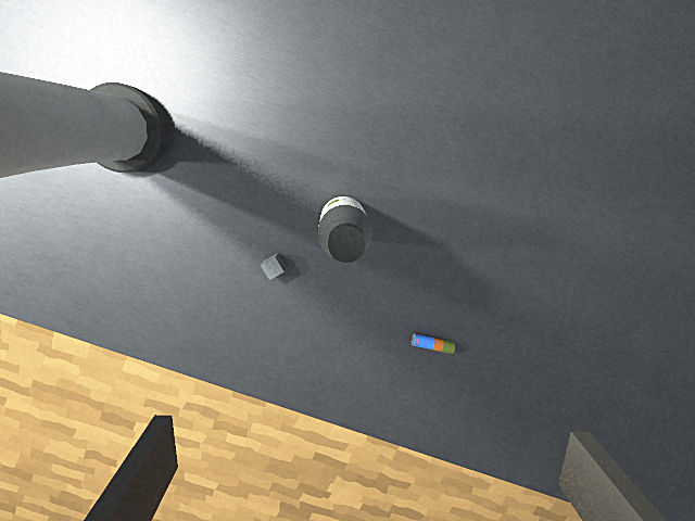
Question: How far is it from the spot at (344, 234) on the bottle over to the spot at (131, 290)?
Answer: 30.4 cm

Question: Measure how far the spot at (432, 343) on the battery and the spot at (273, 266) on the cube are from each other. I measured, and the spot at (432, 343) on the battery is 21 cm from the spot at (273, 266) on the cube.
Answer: 21 cm

